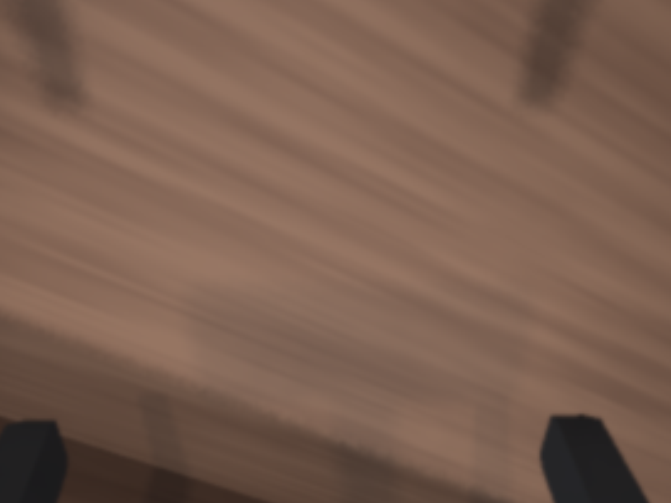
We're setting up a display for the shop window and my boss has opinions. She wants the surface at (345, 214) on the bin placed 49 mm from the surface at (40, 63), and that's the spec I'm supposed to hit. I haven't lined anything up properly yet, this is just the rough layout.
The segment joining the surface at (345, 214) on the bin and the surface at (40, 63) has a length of 57 mm.
